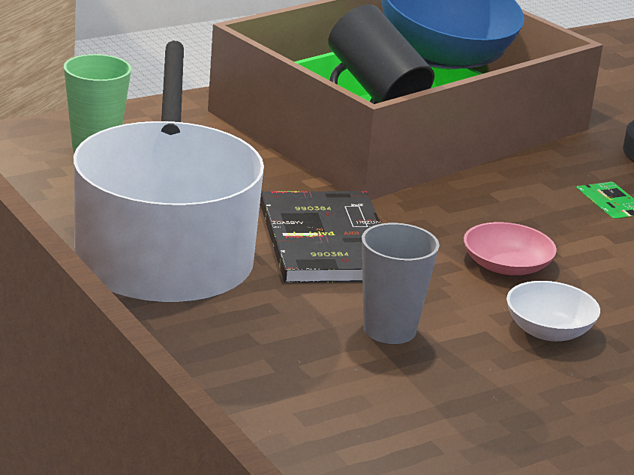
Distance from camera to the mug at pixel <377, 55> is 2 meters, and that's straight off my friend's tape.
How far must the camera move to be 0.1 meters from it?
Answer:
1.9 meters
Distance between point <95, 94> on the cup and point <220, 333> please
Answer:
about 0.42 meters
